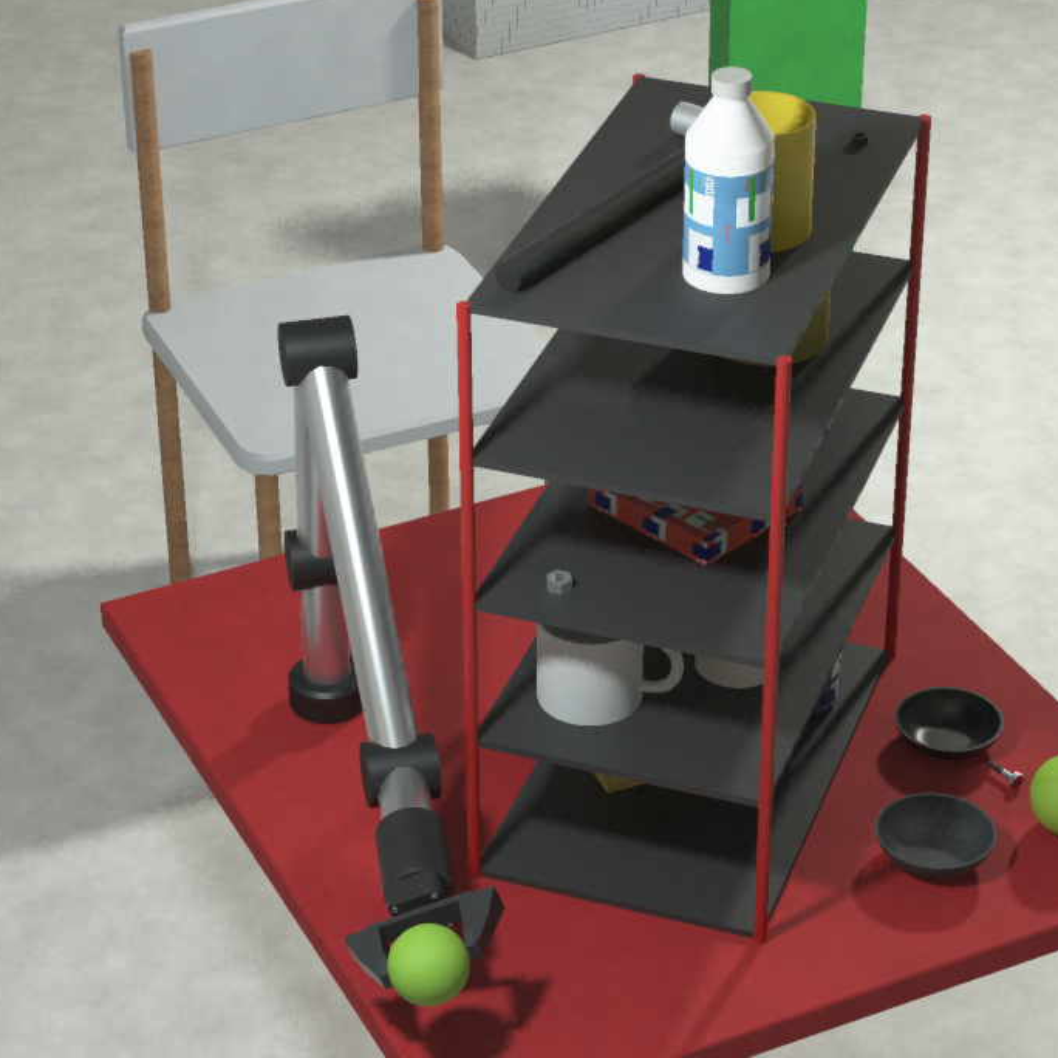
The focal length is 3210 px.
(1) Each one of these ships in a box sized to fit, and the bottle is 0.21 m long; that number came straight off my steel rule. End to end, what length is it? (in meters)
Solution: 0.21 m
